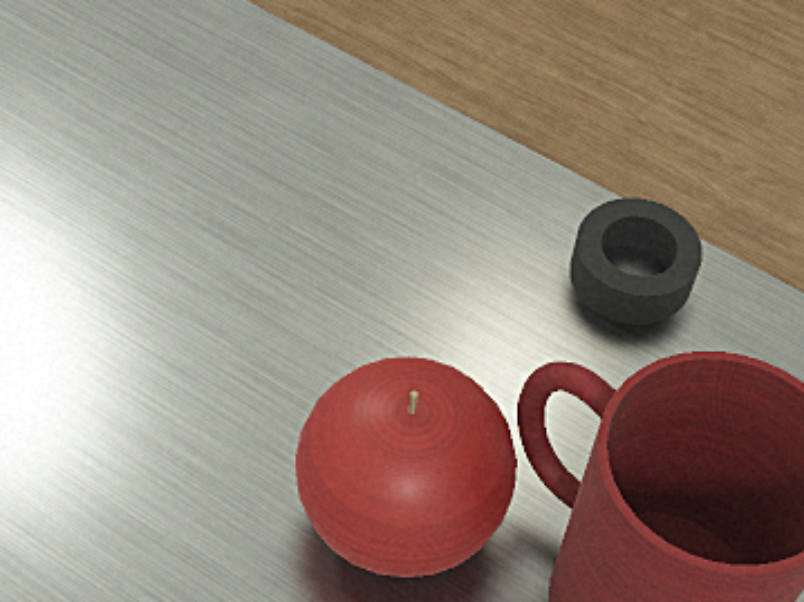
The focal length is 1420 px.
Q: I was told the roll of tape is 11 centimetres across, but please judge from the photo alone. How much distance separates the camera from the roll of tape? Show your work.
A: True span ~ 5.1 cm
Edge pixels: (574, 246), (695, 276)
Span in the image = sqrt((695 - 574)**2 + (276 - 246)**2) = 125 px
Depth = focal length * true span / span in the image = 1420 * 5.1 / 125 = 57.9 cm
